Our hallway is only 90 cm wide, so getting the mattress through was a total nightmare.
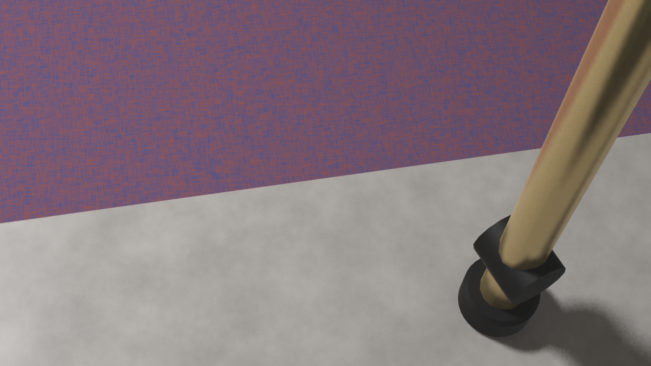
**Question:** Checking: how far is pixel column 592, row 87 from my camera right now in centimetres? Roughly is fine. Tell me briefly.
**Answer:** The distance between the lens and pixel column 592, row 87 is 57 cm.

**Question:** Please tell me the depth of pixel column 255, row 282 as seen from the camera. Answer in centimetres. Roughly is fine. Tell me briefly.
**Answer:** Along the camera's viewing axis, pixel column 255, row 282 is 91 cm out.

